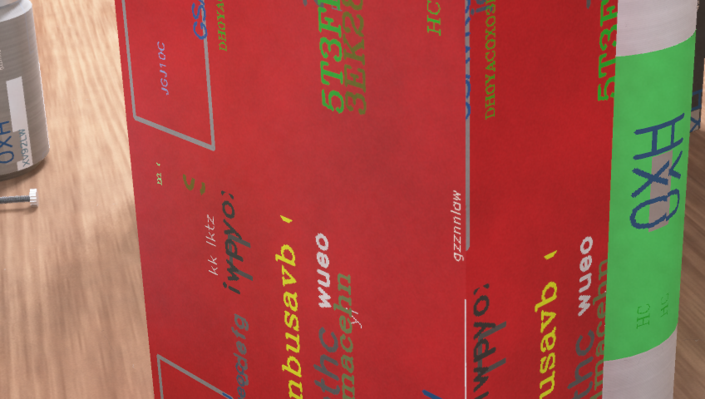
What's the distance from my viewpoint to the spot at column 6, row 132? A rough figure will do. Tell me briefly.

Somewhere near 0.77 meters.

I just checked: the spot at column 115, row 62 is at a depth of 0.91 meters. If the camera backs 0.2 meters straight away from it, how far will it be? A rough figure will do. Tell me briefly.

It works out to 1.11 meters.

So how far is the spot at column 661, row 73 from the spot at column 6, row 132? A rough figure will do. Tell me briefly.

It comes to 0.39 meters.

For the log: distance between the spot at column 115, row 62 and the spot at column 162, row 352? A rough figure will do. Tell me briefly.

0.46 meters

